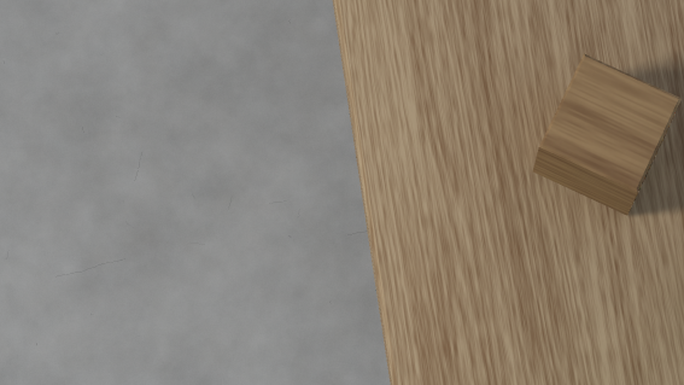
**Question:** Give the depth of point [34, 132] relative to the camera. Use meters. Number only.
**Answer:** 1.985

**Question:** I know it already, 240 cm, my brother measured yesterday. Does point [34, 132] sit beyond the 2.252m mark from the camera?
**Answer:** yes

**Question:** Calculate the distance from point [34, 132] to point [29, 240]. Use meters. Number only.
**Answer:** 0.104

